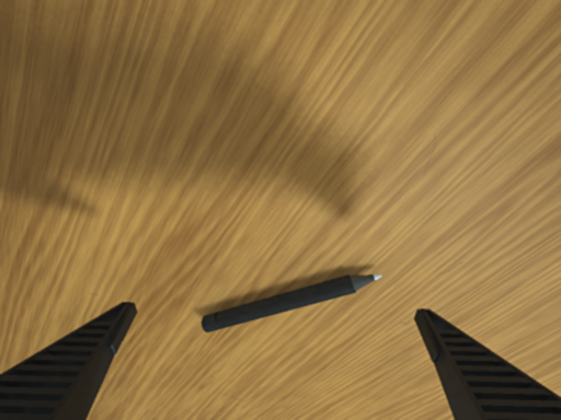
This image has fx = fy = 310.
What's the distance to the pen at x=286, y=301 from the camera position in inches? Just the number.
6.3
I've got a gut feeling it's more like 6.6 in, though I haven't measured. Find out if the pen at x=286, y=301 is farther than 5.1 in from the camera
yes
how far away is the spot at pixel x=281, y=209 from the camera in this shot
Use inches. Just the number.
5.4
